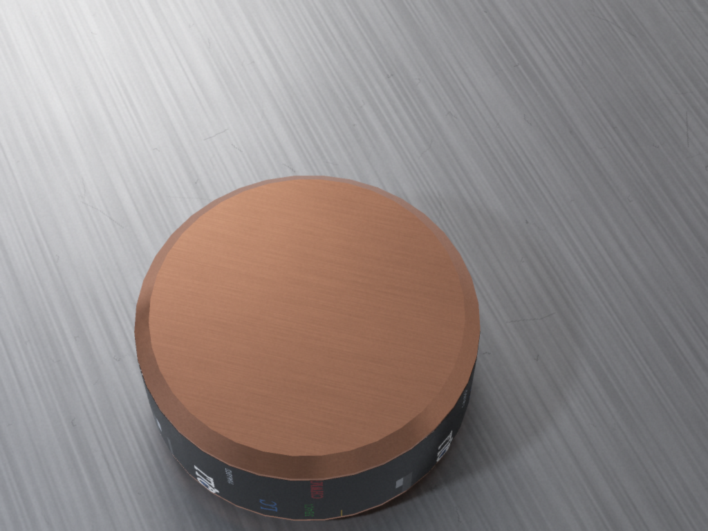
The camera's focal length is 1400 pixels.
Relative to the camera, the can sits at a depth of 13 in.
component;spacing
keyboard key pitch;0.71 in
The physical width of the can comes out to 3 in.
